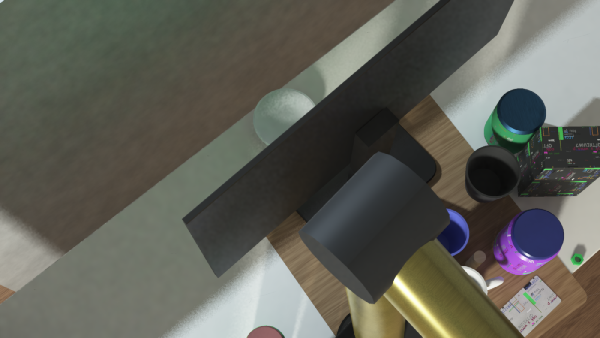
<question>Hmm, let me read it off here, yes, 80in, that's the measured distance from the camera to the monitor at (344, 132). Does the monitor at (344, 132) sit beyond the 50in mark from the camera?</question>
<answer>yes</answer>
